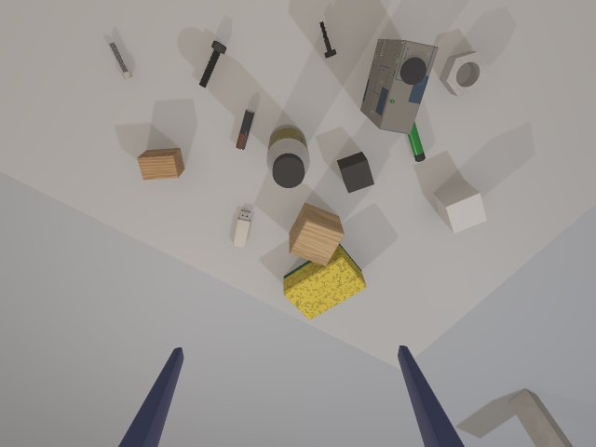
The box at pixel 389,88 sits 11.9 inches from the camera.
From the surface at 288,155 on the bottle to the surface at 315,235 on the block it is 4.9 inches.
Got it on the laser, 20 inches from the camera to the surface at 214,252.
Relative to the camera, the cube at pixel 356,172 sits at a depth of 16.6 inches.
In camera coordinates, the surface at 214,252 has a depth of 20 inches.
